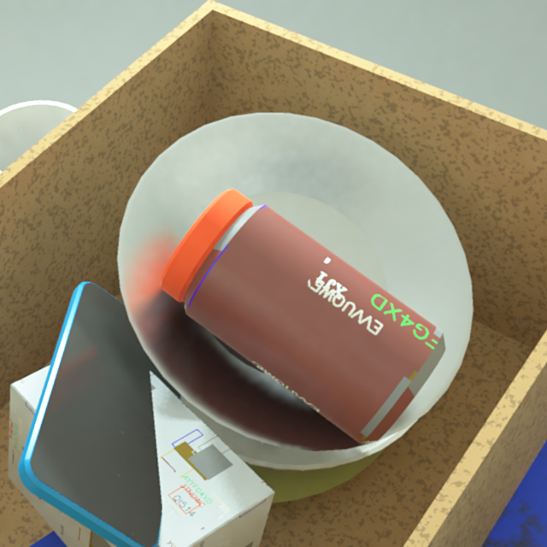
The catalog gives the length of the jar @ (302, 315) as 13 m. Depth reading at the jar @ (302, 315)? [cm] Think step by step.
13 m can't be right, so I'll go by the picture.
Physical size ~ 13.4 cm
Edge pixels: (188, 230), (414, 396)
Size in the image = sqrt((414 - 188)**2 + (396 - 230)**2) = 280 px
Focal length ~ 1100 px
Distance = focal length * physical size / size in the image = 1100 * 13.4 / 280 = 52.6 cm
